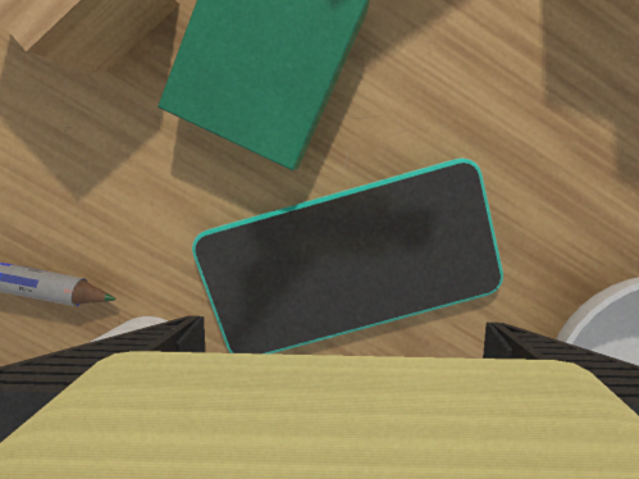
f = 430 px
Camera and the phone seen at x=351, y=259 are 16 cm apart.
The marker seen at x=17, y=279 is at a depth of 16.3 cm.
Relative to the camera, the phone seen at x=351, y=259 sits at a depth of 16 cm.
